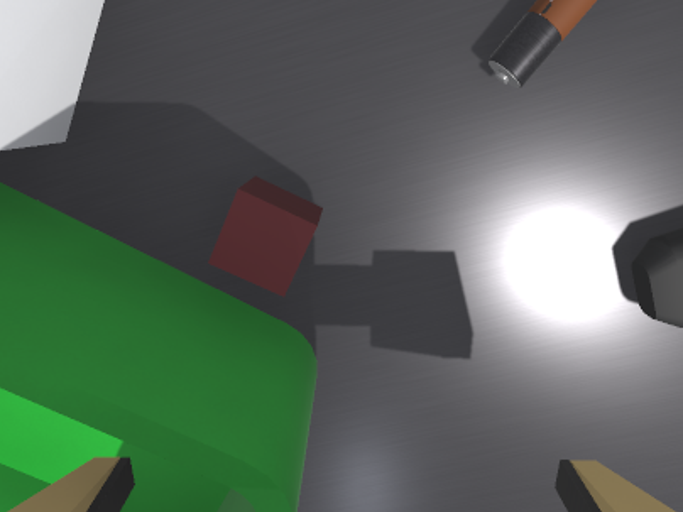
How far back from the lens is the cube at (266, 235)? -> 4.5 inches
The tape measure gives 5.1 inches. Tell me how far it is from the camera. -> 5.1 inches
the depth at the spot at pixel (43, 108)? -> 5.1 inches
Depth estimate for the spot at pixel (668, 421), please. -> 6.7 inches
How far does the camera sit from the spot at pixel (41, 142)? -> 5.3 inches
